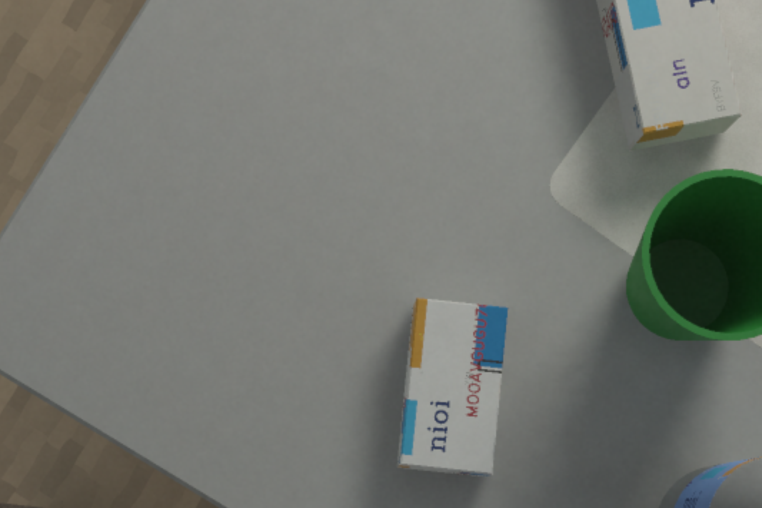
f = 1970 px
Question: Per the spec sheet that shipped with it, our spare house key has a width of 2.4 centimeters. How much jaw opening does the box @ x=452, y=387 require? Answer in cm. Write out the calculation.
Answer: Distance ≈ 86.4 cm
Edge pixels: (405, 382), (499, 392)
Apparent size = √((499 - 405)² + (392 - 382)²) = 95 px
Real size = distance × apparent size / focal length = 86.4 × 95 / 1970 = 4.2 cm
